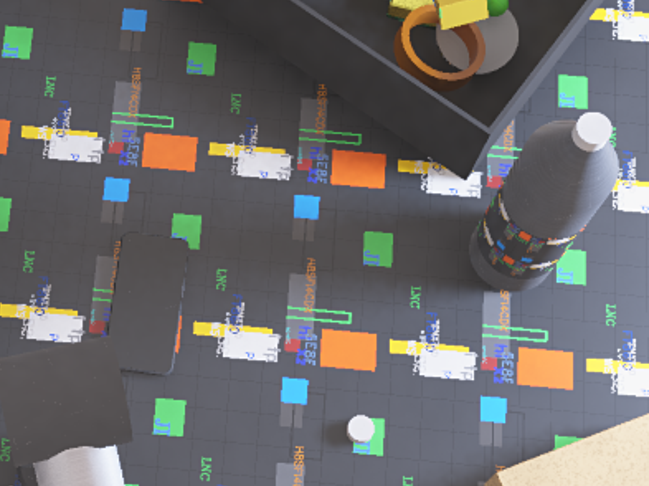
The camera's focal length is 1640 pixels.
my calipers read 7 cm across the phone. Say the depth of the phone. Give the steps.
Real span = 7.0 cm (as stated)
Opposite edges: (113, 299), (180, 308)
Apparent span = sqrt((180 - 113)^2 + (308 - 299)^2) = 68 px
Depth = focal length * real span / apparent span = 1640 * 7.0 / 68 = 168.8 cm
